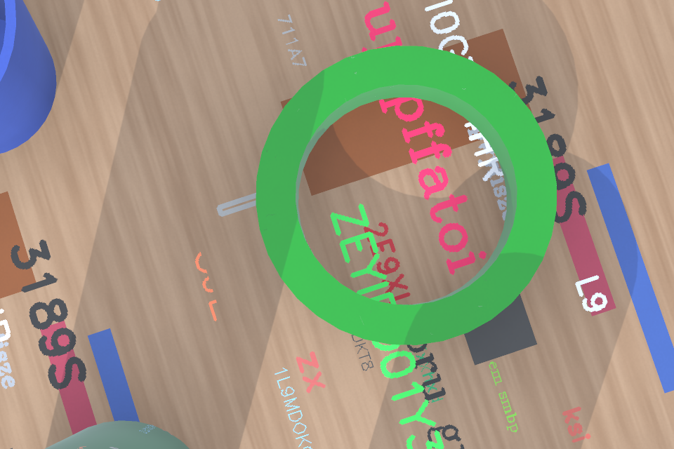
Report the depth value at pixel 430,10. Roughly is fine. 41 cm
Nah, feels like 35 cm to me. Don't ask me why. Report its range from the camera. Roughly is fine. 41 cm
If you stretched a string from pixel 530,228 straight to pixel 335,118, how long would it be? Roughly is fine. 8 cm
